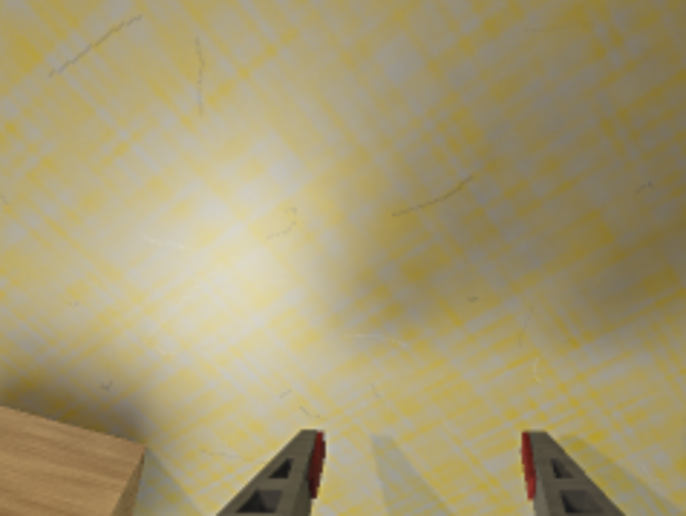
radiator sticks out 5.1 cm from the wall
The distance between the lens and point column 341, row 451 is 20.6 cm.
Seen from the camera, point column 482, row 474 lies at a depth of 20.3 cm.
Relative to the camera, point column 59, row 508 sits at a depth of 18.9 cm.
